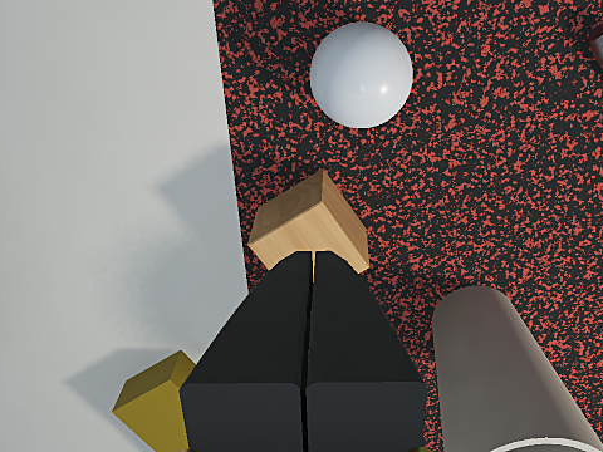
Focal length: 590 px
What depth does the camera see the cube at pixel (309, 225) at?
25.6 cm.
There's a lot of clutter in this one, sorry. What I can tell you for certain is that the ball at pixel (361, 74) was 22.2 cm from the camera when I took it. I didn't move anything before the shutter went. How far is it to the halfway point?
11.1 cm.
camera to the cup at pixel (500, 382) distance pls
23.6 cm.
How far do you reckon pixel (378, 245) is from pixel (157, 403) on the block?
15.1 cm.
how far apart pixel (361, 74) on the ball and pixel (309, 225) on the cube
6.9 cm.
